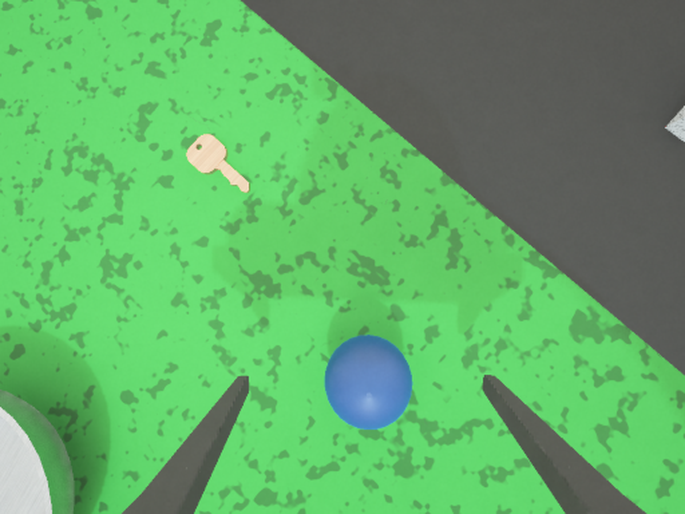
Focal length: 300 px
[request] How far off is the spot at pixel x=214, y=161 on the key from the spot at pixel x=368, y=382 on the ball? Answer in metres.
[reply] 0.154
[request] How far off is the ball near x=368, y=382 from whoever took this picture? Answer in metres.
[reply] 0.129
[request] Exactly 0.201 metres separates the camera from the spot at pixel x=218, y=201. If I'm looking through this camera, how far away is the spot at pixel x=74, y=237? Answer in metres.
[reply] 0.205
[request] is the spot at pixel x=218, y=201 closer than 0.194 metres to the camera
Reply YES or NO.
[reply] NO
